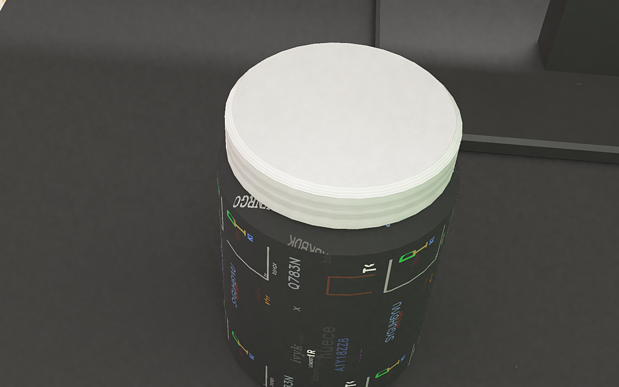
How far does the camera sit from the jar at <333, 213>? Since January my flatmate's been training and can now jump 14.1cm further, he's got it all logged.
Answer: 18.8cm
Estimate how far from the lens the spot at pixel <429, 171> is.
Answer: 19.1cm
